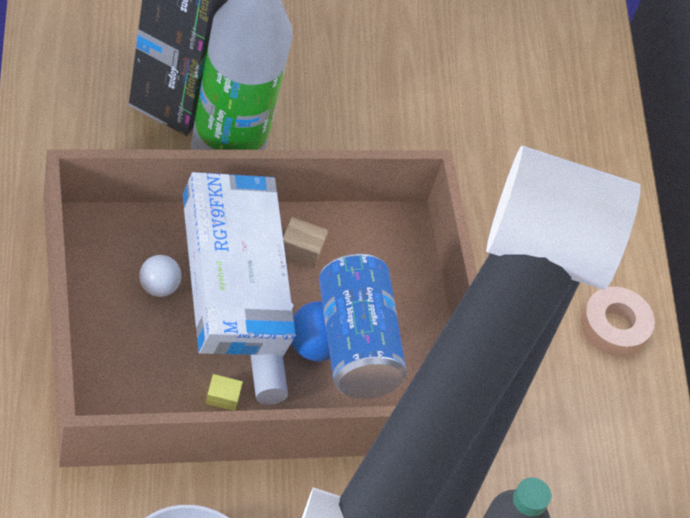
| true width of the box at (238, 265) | 0.09 m |
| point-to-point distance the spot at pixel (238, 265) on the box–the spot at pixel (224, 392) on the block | 0.12 m |
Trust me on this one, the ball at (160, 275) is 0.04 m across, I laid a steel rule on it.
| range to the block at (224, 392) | 1.72 m |
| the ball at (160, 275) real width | 0.04 m |
